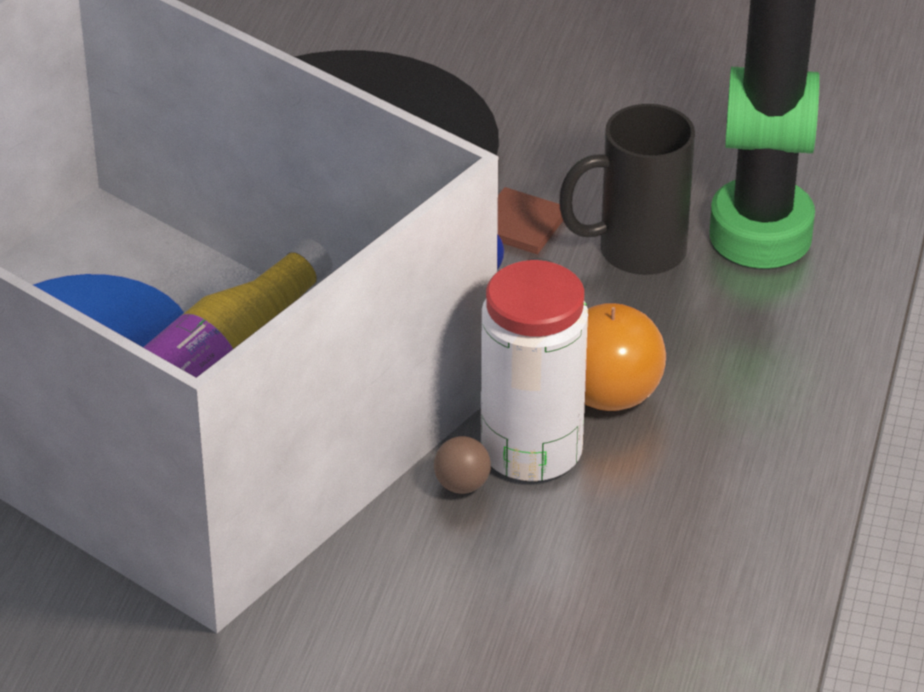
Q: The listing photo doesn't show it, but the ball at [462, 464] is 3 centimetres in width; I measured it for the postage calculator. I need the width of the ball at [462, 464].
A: 3 centimetres
